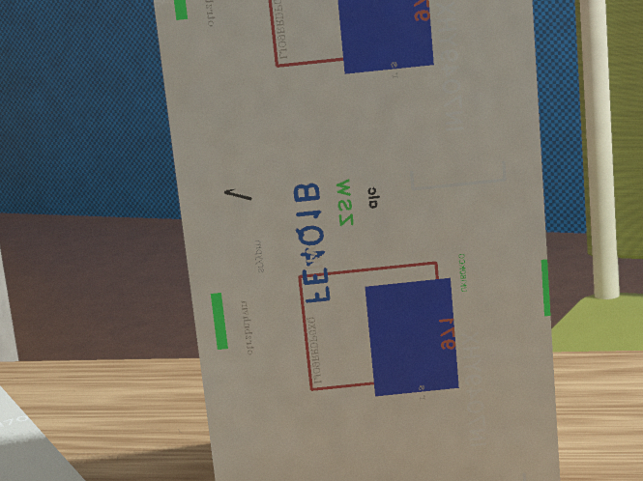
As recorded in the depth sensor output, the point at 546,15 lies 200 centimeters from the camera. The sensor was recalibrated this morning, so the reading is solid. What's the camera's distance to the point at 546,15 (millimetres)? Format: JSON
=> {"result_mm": 2000}
